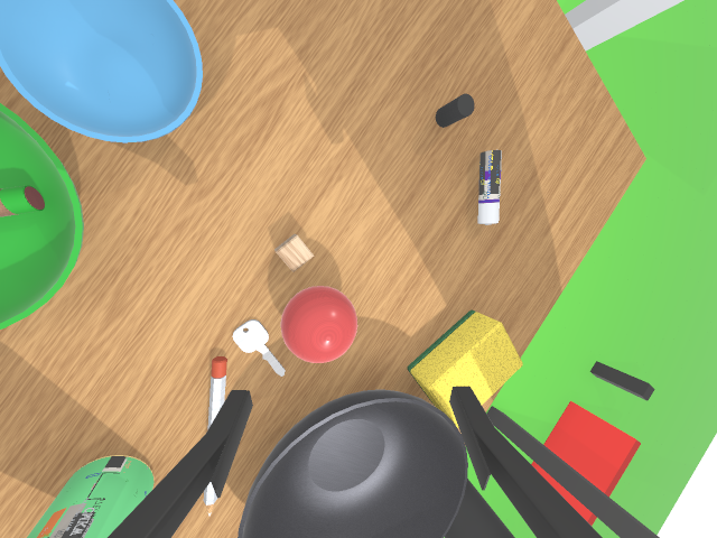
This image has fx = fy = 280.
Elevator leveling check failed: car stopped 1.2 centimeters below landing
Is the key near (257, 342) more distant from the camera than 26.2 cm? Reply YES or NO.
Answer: NO
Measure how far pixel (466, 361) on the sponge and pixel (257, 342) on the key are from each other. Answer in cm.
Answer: approximately 18 cm
